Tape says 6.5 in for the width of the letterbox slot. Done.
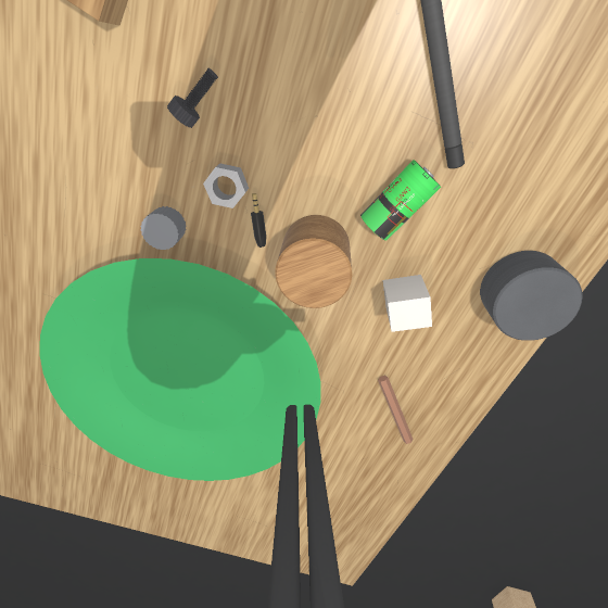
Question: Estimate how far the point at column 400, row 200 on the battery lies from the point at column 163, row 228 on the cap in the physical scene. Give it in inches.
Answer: 6.6

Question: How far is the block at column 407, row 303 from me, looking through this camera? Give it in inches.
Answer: 11.6

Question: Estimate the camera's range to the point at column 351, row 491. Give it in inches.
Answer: 17.9

